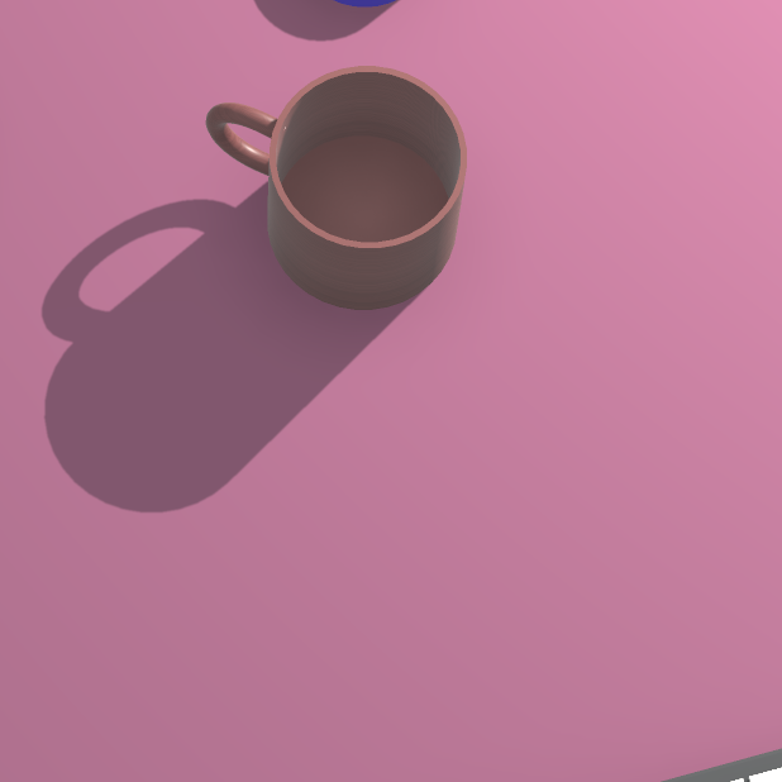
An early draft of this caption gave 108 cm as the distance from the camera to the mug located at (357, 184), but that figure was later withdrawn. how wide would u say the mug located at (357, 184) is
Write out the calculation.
Depth: about 183.3 cm
Edge pixels: (267, 226), (458, 123)
Size in pixels = sqrt((458 - 267)^2 + (226 - 123)^2) = 217 px
Focal length: about 3930 px
Real size = depth * size in pixels / focal length = 183.3 * 217 / 3930 = 10.1 cm
